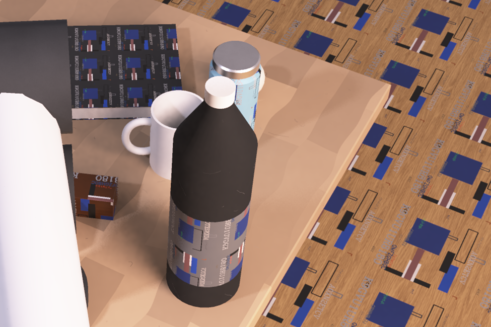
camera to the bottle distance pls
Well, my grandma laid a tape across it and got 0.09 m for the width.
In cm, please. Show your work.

True size = 9.0 cm (your figure)
Endpoints: (170, 186), (251, 196)
Size in the image = sqrt((251 - 170)**2 + (196 - 186)**2) = 82 px
Focal length ~ 1120 px
Depth = focal length * true size / size in the image = 1120 * 9.0 / 82 = 122.9 cm
